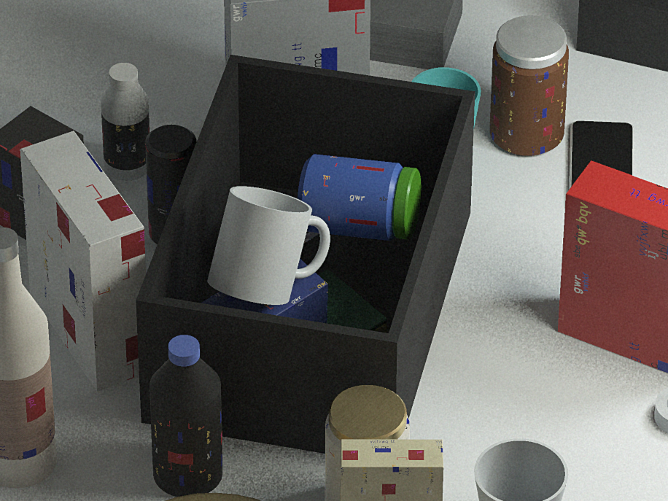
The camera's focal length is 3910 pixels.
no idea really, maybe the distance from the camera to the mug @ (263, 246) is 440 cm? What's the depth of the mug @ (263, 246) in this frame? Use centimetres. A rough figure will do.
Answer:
383 cm
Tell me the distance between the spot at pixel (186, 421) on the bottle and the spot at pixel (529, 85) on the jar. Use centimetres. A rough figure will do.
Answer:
61 cm
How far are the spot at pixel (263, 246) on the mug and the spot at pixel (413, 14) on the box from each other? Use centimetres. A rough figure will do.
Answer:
56 cm
